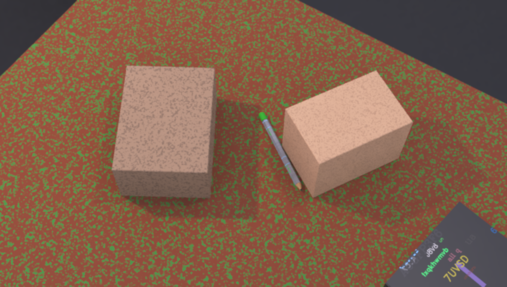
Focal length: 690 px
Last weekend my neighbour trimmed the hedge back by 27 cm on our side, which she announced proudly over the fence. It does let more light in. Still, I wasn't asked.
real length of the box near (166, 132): 17.1 cm
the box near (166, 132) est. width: 12.2 cm
